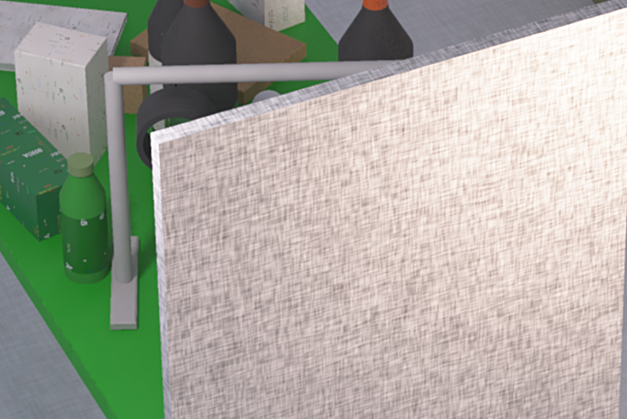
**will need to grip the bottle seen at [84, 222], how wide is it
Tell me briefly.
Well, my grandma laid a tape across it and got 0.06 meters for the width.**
Using the given value, 0.06 meters.

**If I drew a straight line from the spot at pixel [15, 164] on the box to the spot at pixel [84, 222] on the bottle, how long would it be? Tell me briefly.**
Straight line: 0.19 meters.

